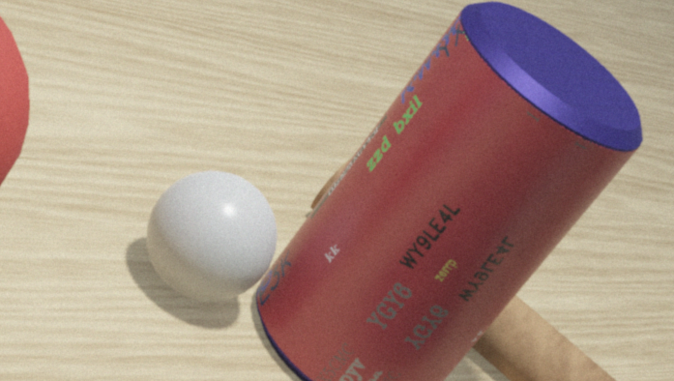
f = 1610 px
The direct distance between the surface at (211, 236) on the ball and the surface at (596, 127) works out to 4.6 inches.
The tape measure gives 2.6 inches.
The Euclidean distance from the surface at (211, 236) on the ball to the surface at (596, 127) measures 2.6 inches.
